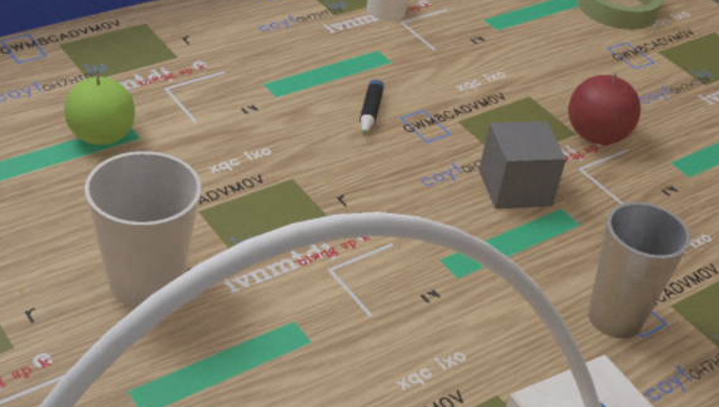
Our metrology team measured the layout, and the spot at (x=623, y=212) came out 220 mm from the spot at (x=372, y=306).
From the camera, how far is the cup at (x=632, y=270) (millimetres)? 868
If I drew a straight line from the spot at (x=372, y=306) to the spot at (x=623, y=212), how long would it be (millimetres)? 220
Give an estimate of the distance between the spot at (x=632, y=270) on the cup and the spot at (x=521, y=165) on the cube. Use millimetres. 178
